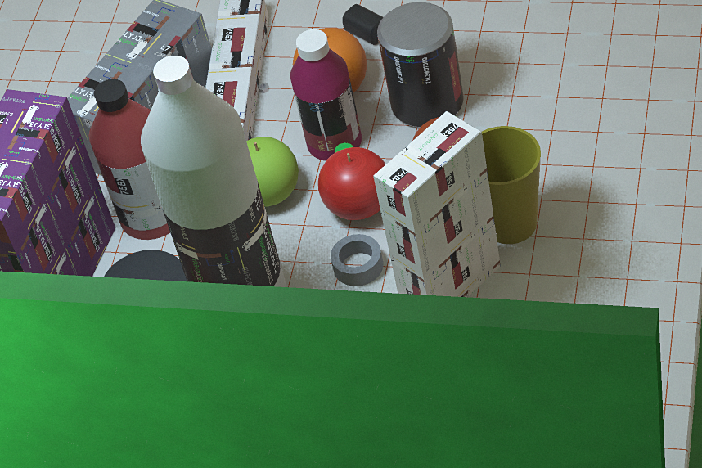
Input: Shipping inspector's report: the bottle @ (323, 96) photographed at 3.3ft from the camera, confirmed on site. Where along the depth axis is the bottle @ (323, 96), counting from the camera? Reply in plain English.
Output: The bottle @ (323, 96) has a depth from the camera of 3.3ft.
